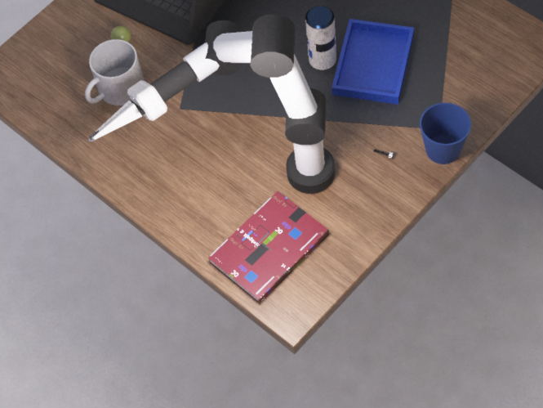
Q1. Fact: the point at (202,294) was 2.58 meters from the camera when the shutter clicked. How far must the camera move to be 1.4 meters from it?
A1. 1.18 meters.

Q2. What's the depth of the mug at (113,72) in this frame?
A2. 1.97 meters.

